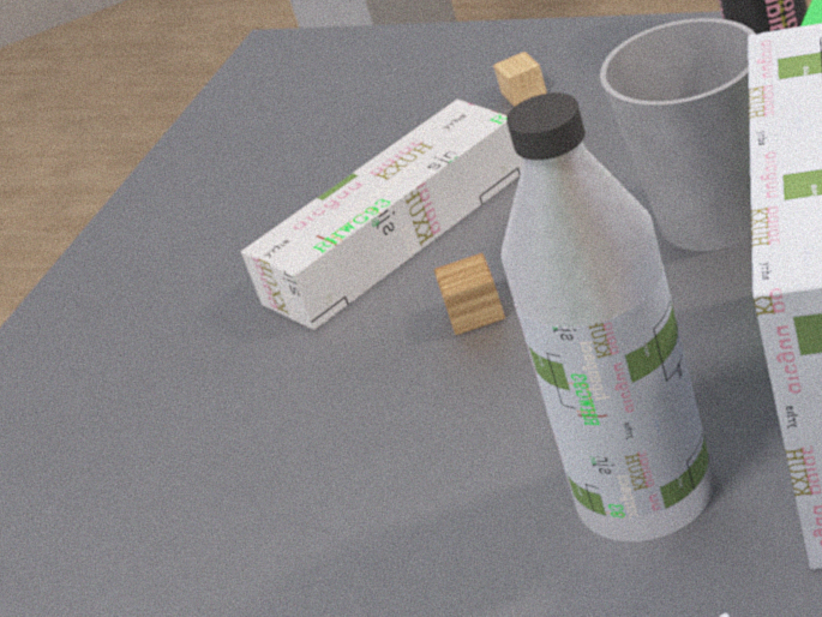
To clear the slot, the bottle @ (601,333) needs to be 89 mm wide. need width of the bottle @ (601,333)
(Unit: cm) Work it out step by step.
Depth: about 78.5 cm
Endpoints: (525, 337), (670, 295)
Apparent span = sqrt((670 - 525)^2 + (337 - 295)^2) = 151 px
Focal length: about 1850 px
Physical span = depth * apparent span / focal length = 78.5 * 151 / 1850 = 6.4 cm
